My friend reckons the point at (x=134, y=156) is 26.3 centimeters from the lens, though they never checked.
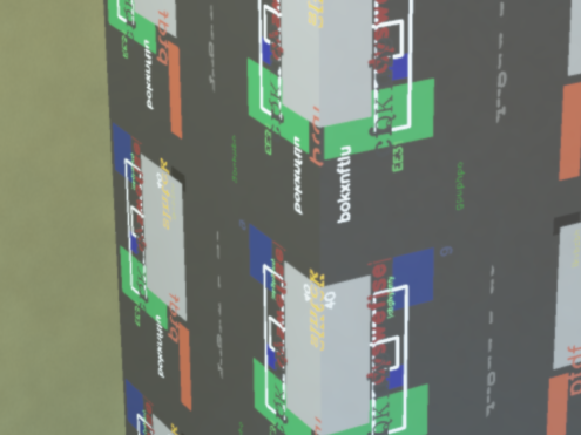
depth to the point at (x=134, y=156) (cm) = 35.5
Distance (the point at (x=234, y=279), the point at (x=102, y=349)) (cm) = 13.6
